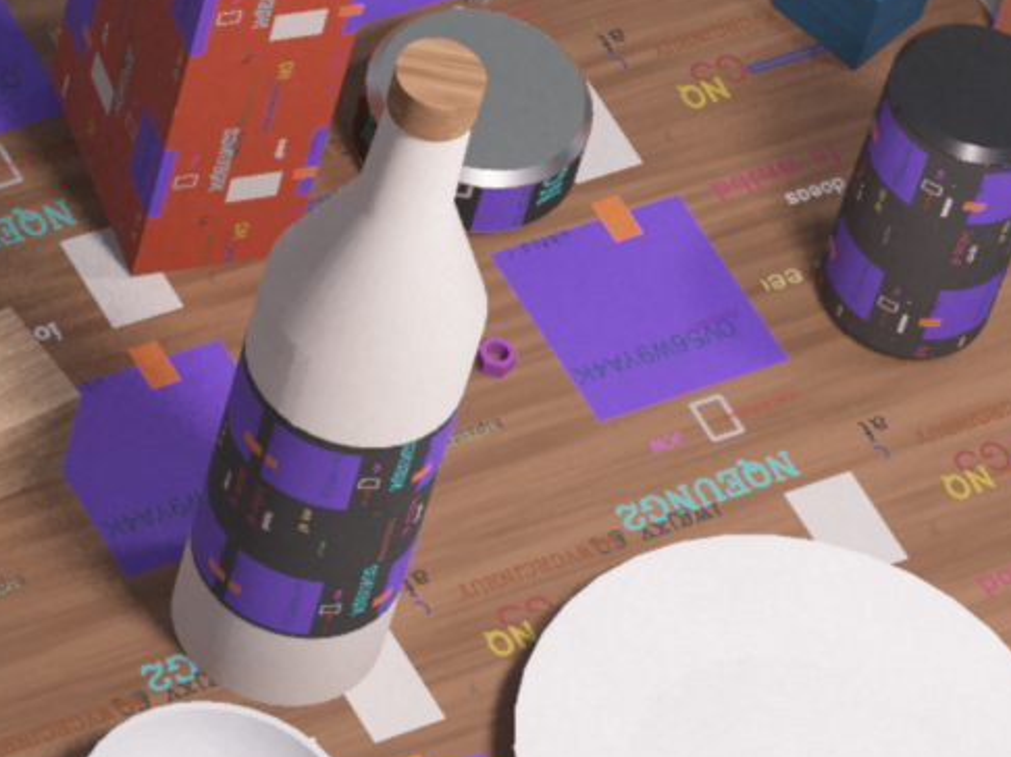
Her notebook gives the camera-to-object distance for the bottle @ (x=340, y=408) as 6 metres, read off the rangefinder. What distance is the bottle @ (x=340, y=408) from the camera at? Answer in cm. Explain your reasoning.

Depth = 600.0 cm (as stated)
Answer: 600.0 cm
